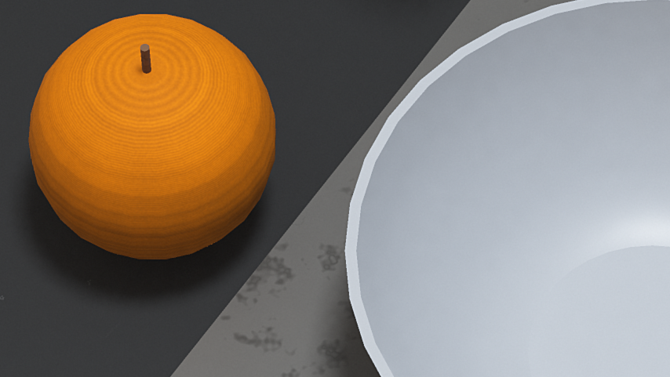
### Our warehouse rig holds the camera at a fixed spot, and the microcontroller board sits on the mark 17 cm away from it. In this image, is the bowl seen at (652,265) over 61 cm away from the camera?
Yep.

